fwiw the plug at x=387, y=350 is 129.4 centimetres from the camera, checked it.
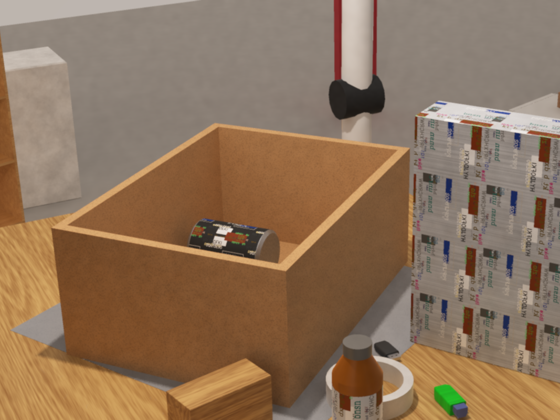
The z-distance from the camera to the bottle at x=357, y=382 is 108.9 centimetres.
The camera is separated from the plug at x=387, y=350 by 129.4 centimetres.
